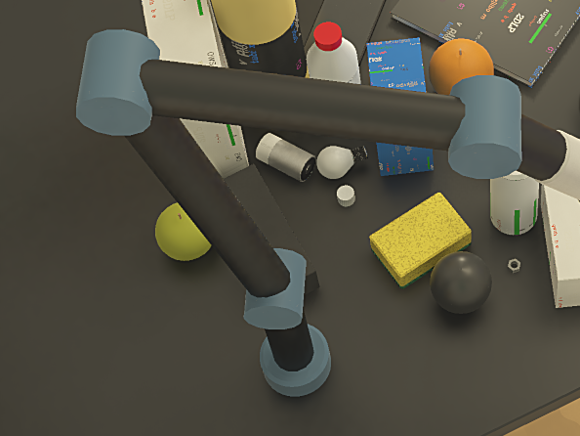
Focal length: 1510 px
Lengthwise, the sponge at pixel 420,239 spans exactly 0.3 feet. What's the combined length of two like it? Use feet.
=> 0.6 feet
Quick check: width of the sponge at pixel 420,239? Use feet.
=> 0.2 feet
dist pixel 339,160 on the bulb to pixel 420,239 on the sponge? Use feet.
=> 0.4 feet
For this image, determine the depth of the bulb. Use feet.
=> 5.1 feet
